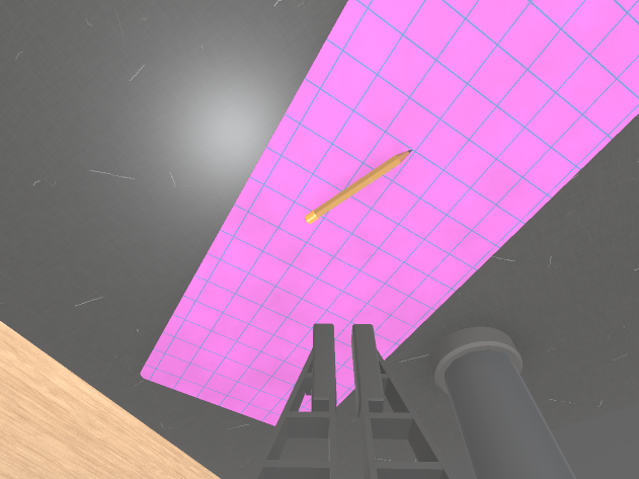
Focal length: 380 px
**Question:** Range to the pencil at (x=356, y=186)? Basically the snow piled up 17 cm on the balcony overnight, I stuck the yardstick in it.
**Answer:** 30 cm from the camera.

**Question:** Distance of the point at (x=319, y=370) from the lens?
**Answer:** About 12.3 cm.

